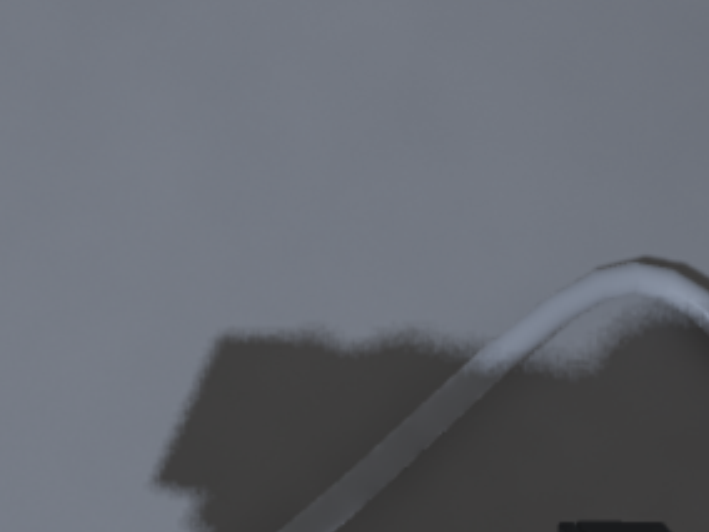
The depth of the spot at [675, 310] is 21 centimetres.
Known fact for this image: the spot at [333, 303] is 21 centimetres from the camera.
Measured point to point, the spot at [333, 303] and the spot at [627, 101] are 7 centimetres apart.
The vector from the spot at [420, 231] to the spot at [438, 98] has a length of 3 centimetres.
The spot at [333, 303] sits 21 centimetres from the camera.
